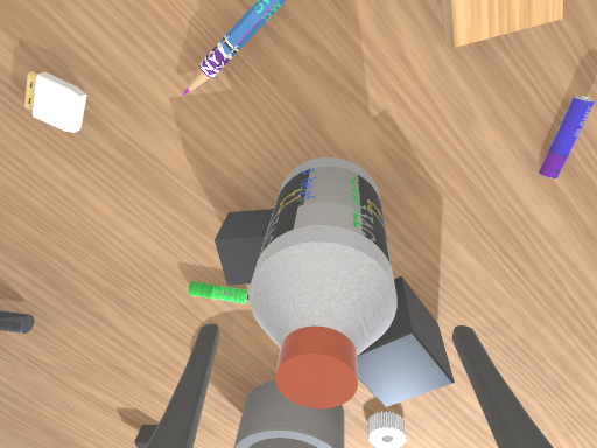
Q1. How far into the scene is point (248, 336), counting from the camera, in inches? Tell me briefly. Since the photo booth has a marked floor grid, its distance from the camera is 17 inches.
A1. Using the given value, 17 inches.

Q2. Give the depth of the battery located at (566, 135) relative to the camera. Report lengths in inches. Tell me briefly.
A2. 11.1 inches from the camera.

